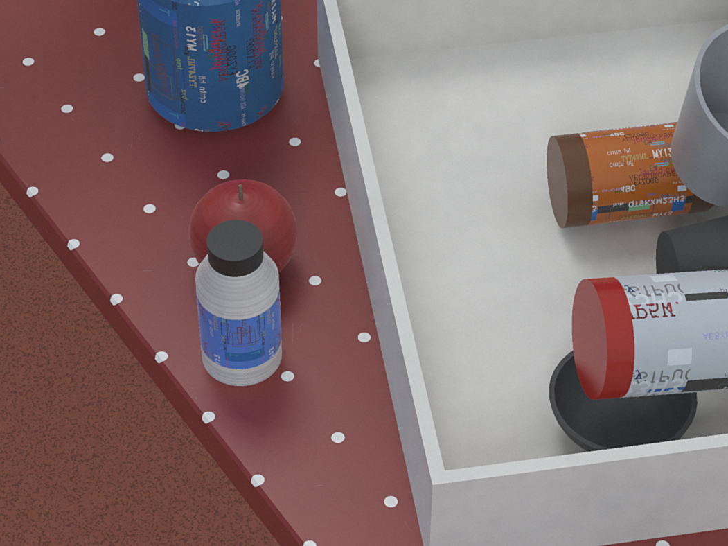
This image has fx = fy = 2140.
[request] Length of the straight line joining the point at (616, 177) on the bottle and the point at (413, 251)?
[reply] 12.8 cm
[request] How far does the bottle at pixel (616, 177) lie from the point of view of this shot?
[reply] 124.6 cm
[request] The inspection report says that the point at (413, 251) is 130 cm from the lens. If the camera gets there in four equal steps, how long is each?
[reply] 32.5 cm
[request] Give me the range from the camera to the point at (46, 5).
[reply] 145.2 cm
